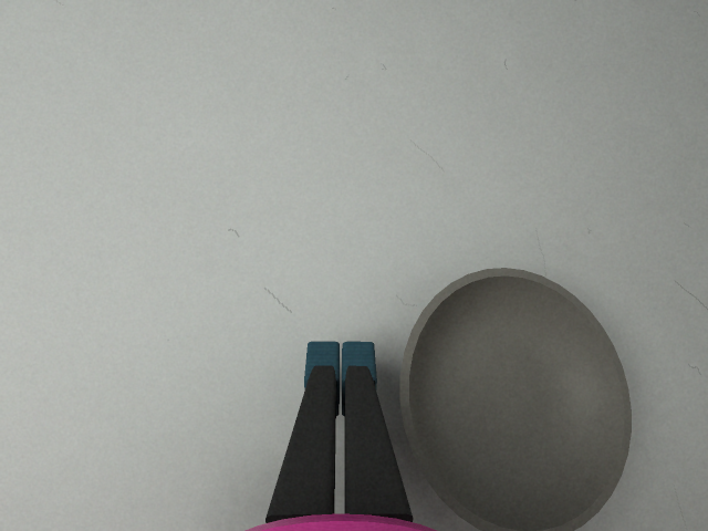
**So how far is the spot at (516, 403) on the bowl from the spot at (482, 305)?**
3.7cm

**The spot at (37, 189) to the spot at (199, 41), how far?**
8.2cm

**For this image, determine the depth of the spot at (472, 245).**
18.2cm

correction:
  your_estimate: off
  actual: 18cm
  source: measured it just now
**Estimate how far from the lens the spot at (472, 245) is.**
18cm

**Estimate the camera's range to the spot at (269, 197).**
16.3cm

